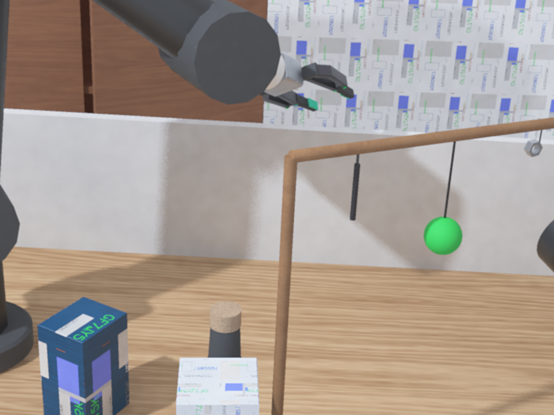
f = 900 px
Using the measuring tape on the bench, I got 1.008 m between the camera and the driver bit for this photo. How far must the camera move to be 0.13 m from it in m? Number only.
0.878

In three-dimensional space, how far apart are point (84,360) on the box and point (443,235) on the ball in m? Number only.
0.489

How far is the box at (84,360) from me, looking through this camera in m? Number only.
1.165

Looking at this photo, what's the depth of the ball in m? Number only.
1.079

